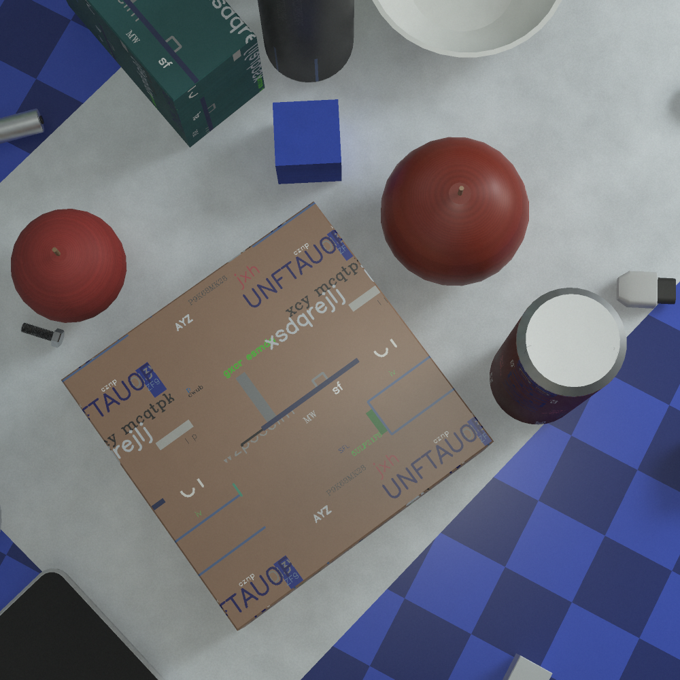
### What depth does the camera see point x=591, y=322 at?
around 666 mm

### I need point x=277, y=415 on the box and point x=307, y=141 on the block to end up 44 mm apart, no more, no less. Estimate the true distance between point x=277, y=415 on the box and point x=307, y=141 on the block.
around 159 mm

